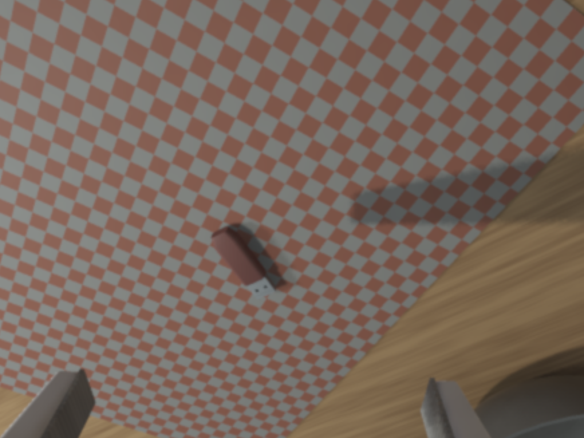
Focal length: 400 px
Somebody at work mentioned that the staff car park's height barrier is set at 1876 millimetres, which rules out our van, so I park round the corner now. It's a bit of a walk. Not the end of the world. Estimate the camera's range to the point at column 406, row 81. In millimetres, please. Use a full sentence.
The depth at the point at column 406, row 81 is 167 millimetres.
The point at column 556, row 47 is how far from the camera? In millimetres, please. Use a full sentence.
Relative to the camera, the point at column 556, row 47 sits at a depth of 160 millimetres.
